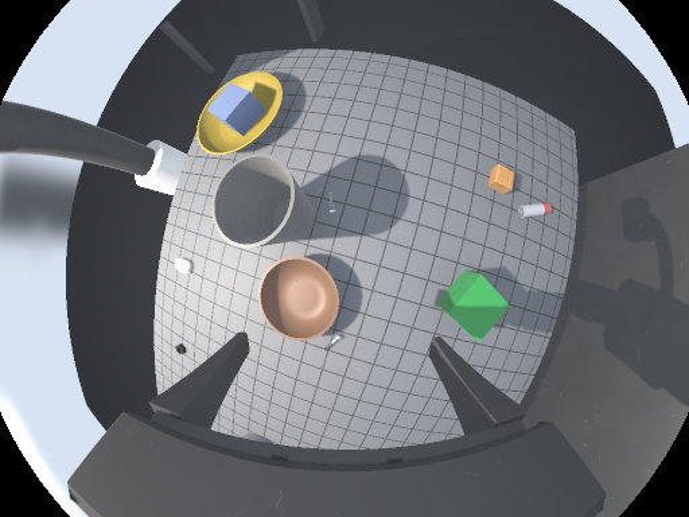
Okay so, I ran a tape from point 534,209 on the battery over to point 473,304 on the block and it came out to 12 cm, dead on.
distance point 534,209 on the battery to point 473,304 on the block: 12 cm
